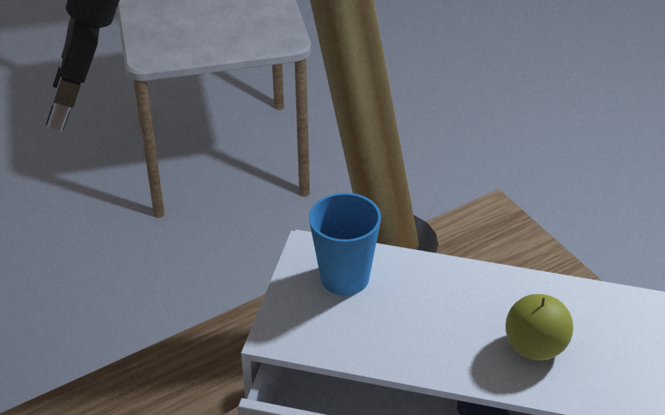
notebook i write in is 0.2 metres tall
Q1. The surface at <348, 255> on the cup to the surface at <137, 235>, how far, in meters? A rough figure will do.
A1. 1.9 metres or so.

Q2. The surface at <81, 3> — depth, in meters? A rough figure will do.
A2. Its depth is about 1.7 metres.

